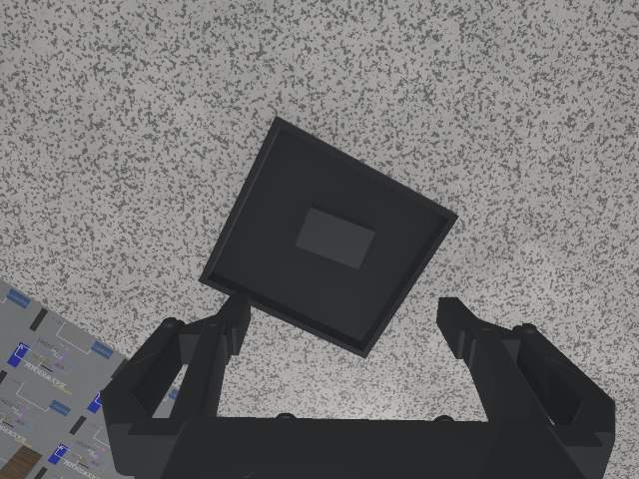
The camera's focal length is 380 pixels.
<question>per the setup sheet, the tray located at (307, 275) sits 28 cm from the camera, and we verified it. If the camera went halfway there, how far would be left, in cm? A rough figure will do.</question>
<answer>14 cm.</answer>
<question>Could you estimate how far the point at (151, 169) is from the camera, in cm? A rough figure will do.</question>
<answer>Around 26 cm.</answer>
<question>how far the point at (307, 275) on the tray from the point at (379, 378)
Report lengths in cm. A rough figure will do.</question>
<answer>Around 11 cm.</answer>
